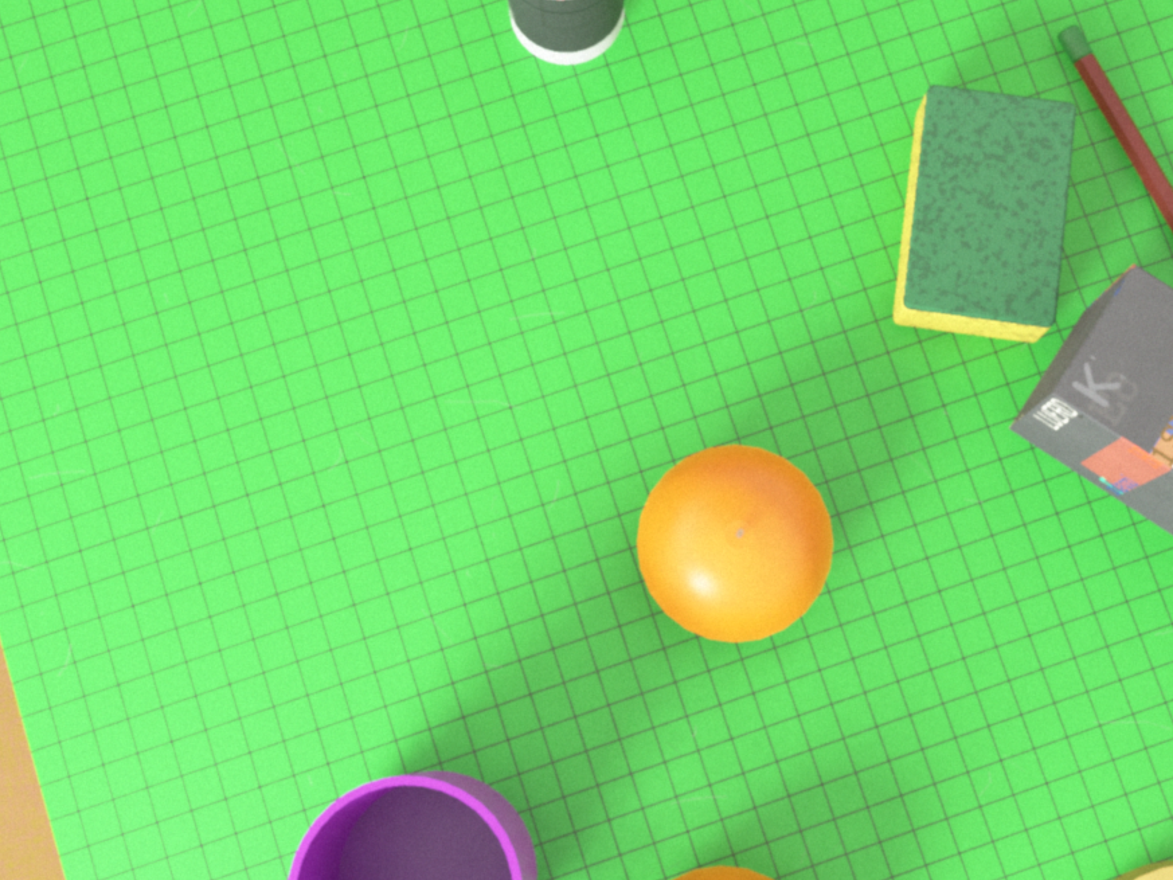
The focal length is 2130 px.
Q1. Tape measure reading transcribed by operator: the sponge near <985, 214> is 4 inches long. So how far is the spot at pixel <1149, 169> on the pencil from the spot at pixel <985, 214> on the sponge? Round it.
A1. I get 3 inches.

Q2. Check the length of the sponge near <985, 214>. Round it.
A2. From what you told me, 4 inches.

